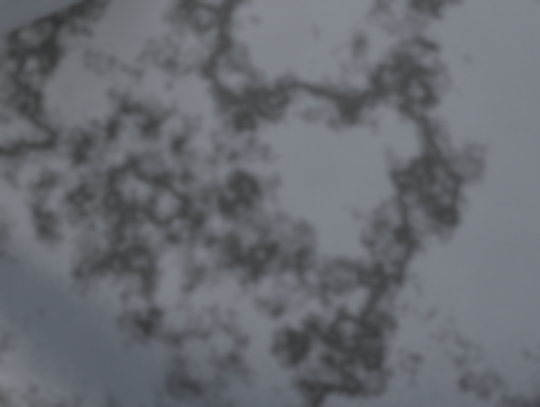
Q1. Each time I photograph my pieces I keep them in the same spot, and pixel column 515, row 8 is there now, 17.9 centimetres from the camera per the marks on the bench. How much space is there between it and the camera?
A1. 17.9 centimetres.

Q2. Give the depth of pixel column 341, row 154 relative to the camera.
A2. 17.4 centimetres.

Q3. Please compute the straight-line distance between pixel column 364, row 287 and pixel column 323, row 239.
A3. 1.1 centimetres.

